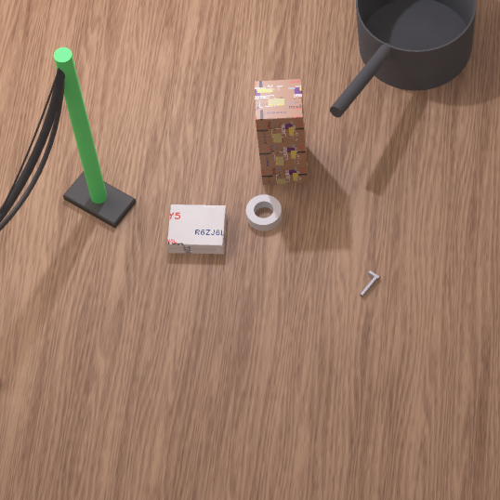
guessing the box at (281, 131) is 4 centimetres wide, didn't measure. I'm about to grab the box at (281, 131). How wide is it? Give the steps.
Distance ≈ 308.6 cm
Edge pixels: (256, 133), (303, 130)
Size in pixels = √((303 − 256)² + (133 − 130)²) = 47 px
Focal length ≈ 1960 px
Real size = distance × size in pixels ÷ focal length = 308.6 × 47 ÷ 1960 = 7.4 cm
